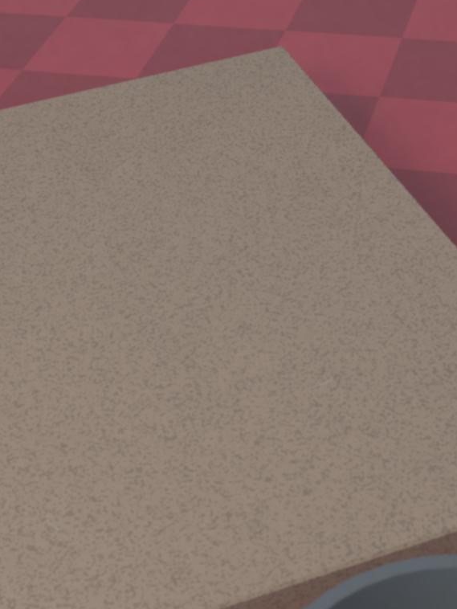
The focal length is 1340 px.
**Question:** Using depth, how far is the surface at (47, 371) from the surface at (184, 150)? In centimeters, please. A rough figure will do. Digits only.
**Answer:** 12

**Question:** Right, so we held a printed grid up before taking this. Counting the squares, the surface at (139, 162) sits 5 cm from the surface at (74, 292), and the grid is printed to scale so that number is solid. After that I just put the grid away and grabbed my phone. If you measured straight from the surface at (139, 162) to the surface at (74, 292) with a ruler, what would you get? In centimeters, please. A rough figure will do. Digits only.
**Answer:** 5

